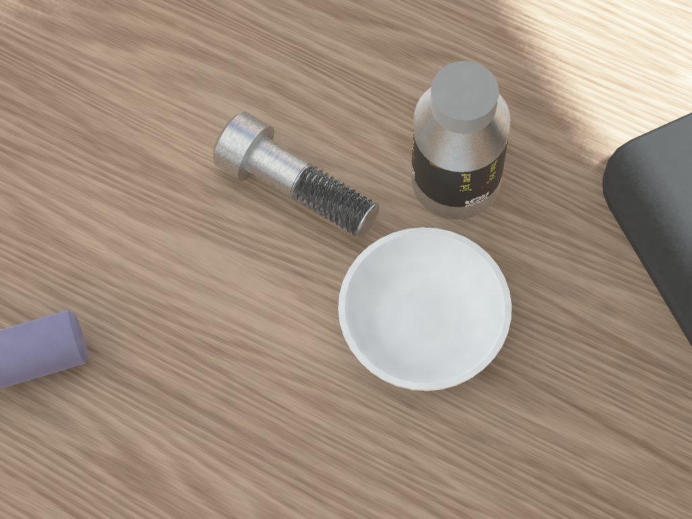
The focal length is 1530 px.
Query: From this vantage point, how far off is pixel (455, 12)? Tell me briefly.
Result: Estimated at 80 centimeters.
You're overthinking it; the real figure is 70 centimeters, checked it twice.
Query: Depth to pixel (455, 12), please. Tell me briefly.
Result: 70 centimeters, going by the figure you gave.
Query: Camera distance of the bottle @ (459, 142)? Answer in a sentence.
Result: That's 60.3 centimeters.
